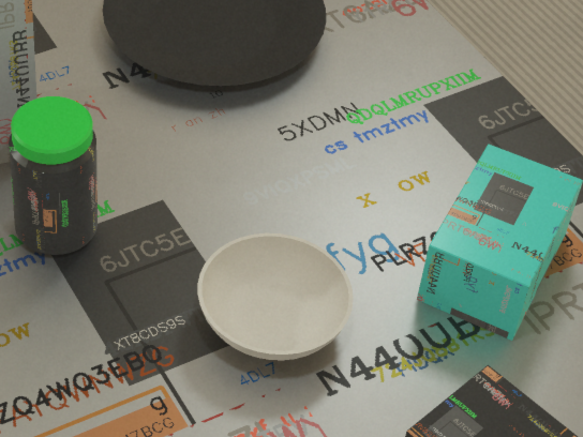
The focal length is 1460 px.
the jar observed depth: 1.052m
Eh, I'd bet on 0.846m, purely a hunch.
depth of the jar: 1.052m
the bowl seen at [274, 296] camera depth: 1.085m
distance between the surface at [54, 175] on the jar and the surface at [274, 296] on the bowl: 0.191m
